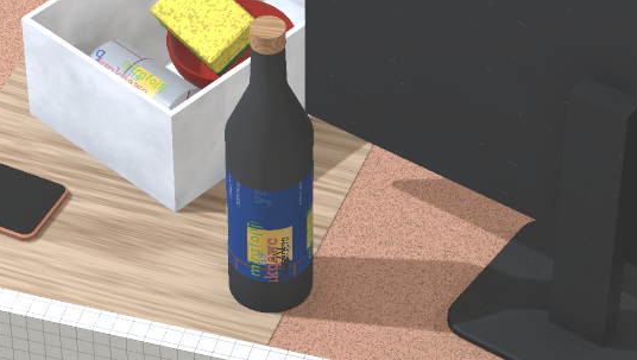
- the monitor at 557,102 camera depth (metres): 2.26
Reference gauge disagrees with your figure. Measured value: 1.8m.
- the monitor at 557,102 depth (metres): 1.8
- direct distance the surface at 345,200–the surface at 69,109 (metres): 0.22
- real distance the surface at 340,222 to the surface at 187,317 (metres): 0.15
